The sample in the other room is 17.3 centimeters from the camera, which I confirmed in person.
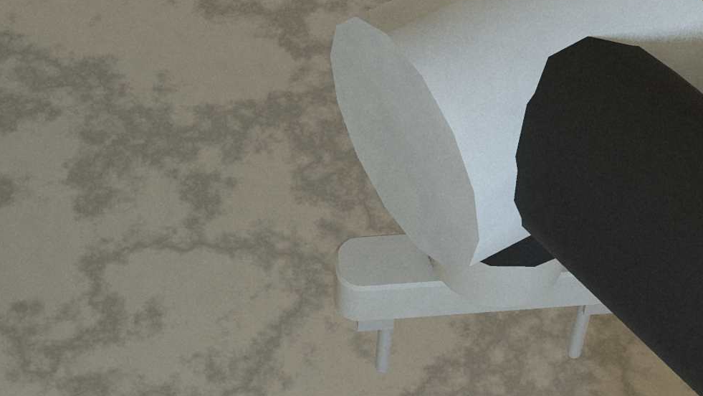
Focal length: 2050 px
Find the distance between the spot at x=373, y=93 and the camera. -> 79.3 centimeters
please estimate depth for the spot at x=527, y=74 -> 75.2 centimeters
